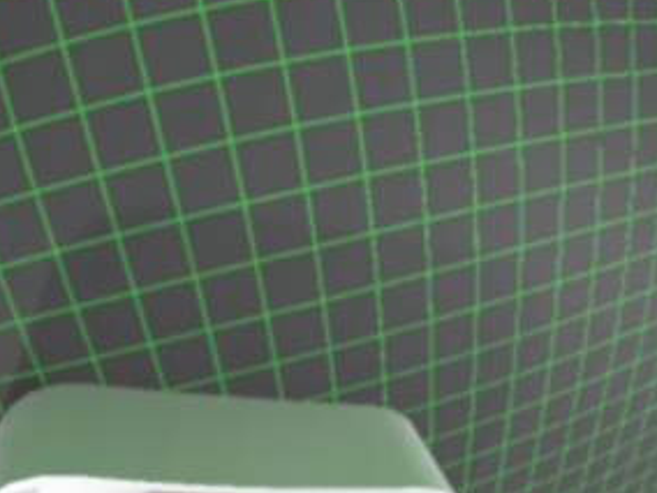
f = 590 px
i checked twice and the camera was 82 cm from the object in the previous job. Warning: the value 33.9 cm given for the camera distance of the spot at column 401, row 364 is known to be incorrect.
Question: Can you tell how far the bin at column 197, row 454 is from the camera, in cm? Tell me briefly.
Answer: 19 cm or so.

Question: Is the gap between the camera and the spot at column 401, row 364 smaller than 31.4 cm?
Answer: yes

